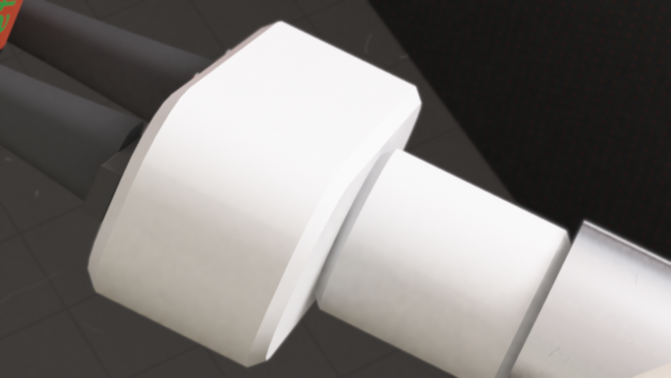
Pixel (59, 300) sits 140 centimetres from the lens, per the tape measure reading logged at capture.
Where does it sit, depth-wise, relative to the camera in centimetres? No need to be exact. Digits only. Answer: 140
